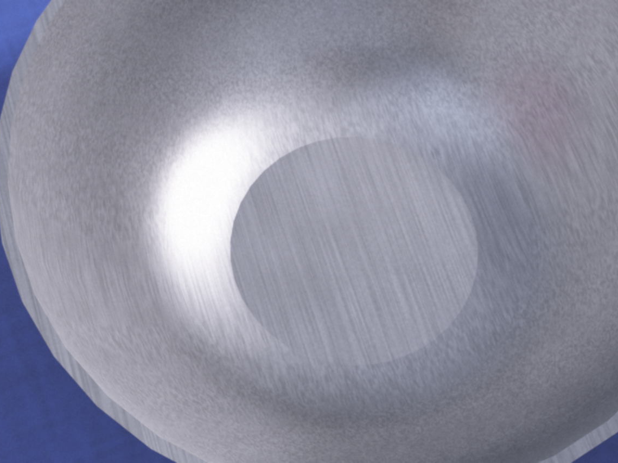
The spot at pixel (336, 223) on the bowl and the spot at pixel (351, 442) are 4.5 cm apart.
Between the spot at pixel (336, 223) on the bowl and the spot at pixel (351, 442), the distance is 4.5 cm.
